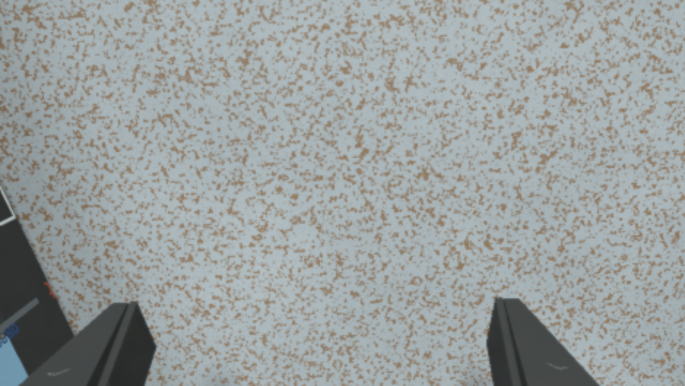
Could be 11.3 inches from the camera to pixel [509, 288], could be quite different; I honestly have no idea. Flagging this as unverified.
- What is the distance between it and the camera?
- 5.8 inches or so.
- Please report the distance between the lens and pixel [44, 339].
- Approximately 5.6 inches.
